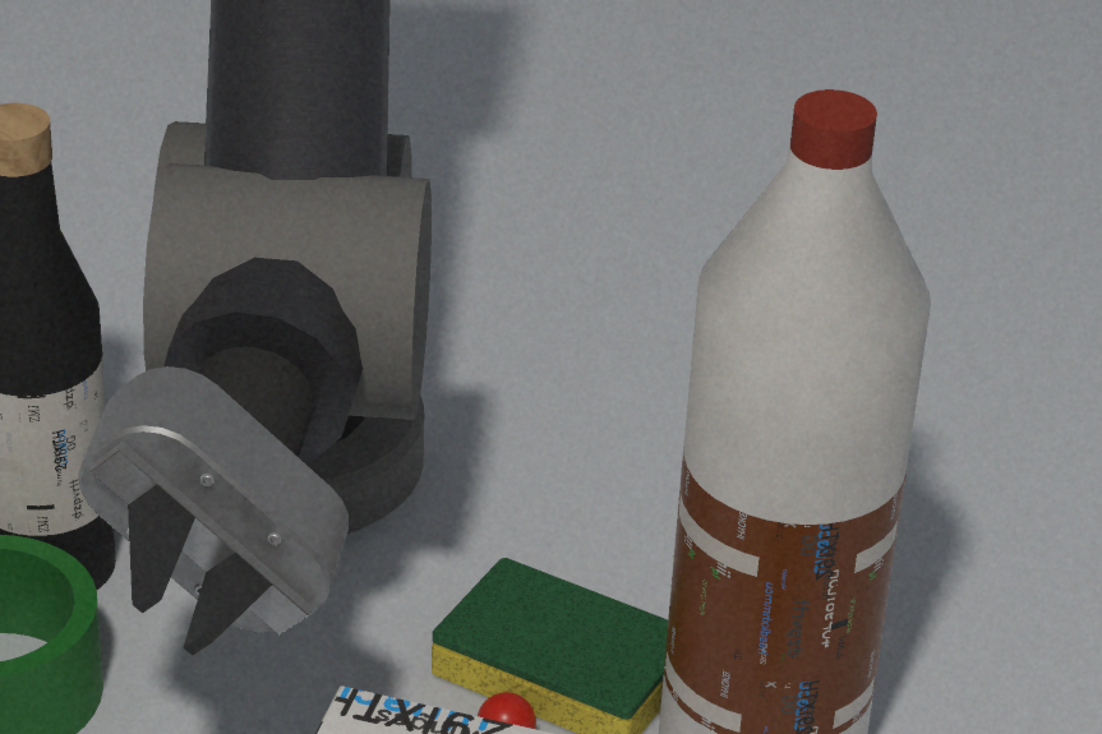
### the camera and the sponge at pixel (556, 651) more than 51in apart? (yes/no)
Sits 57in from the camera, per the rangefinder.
yes

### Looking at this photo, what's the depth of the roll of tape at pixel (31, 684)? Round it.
55in

